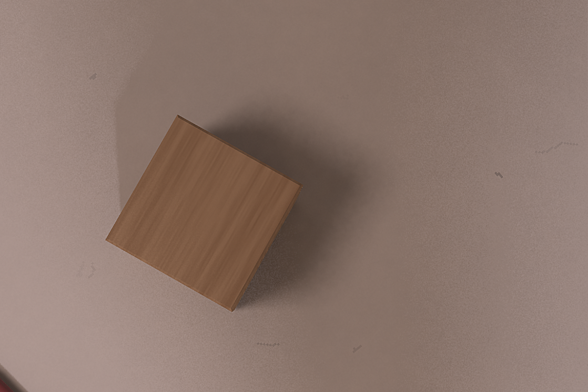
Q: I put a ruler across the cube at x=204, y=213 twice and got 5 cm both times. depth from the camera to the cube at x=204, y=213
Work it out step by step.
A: True size = 5.0 cm, as given
Opposite edges: (141, 177), (268, 249)
Size in the image = sqrt((268 - 141)^2 + (249 - 177)^2) = 146 px
Focal length: about 1030 px
Distance from the camera = focal length * true size / size in the image = 1030 * 5.0 / 146 = 35.3 cm
